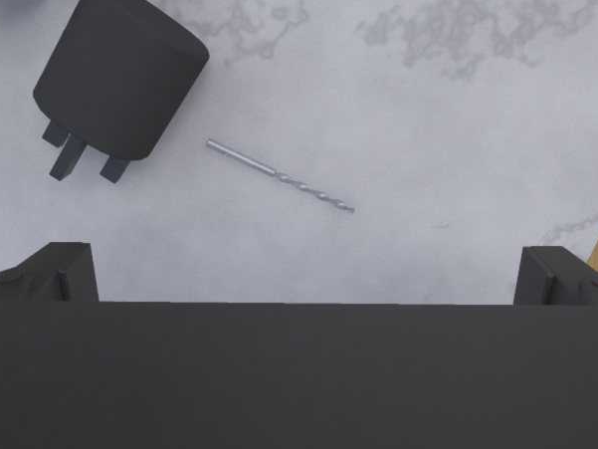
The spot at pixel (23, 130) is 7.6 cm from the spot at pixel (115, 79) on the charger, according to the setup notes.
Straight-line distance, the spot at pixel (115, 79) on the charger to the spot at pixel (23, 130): 7.6 cm.
